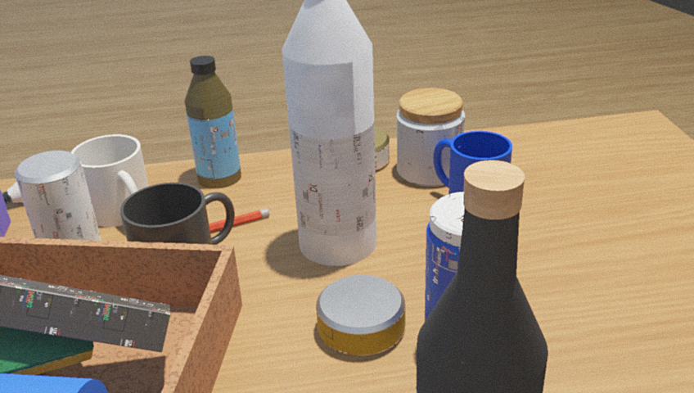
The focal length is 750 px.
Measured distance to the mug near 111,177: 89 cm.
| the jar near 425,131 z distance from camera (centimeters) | 92.7 |
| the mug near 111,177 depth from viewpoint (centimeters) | 89 |
